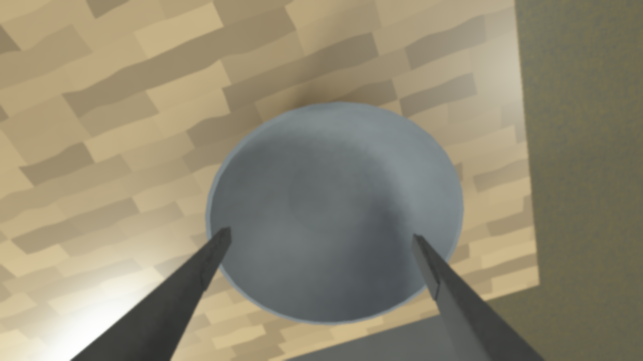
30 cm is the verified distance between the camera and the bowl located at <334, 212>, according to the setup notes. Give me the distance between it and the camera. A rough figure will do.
30 cm
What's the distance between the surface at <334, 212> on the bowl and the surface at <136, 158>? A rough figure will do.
approx. 18 cm
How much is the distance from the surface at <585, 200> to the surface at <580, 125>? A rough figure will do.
approx. 39 cm
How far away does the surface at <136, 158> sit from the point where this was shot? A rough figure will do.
approx. 27 cm
